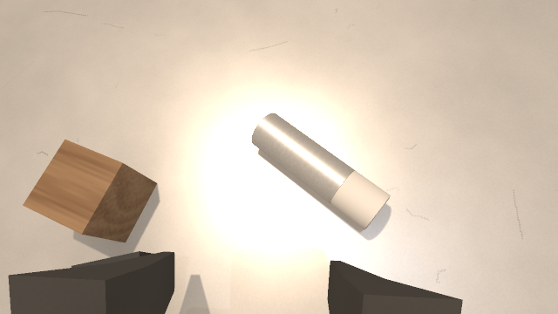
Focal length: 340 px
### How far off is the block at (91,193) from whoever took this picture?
The block at (91,193) is at a depth of 14 centimeters.

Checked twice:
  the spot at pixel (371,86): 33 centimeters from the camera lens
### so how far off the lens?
The depth of the spot at pixel (371,86) is 33 centimeters.

